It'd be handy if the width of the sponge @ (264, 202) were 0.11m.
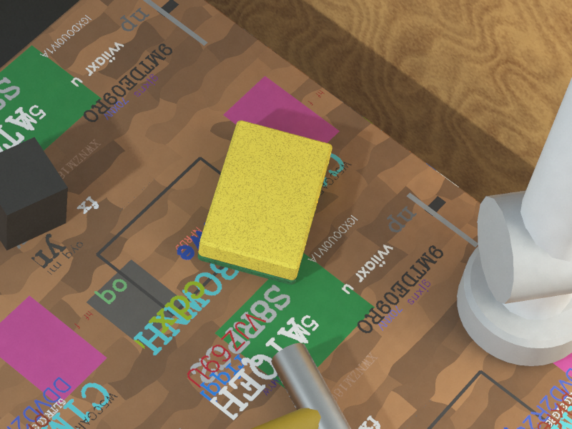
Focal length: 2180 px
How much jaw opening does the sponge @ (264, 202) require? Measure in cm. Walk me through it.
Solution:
Distance ≈ 158.5 cm
Edge pixels: (216, 188), (313, 215)
Size in pixels = √((313 - 216)² + (215 - 188)²) = 101 px
Actual size = distance · size in pixels / focal length = 158.5 · 101 / 2180 = 7.3 cm
